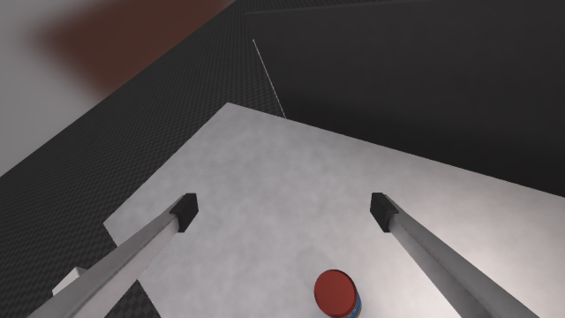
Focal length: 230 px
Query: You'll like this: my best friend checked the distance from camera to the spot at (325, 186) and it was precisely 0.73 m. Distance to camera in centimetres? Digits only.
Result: 73
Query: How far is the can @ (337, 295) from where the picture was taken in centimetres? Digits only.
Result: 41.6
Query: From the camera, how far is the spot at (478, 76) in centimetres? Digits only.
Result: 74.6
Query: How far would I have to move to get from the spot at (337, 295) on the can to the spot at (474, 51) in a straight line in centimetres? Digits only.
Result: 81.3
